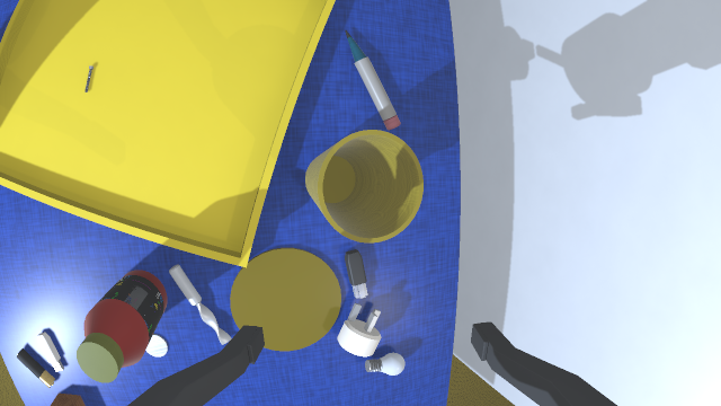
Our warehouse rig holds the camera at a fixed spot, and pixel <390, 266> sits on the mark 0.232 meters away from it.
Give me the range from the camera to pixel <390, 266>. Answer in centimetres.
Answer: 23.2 cm.
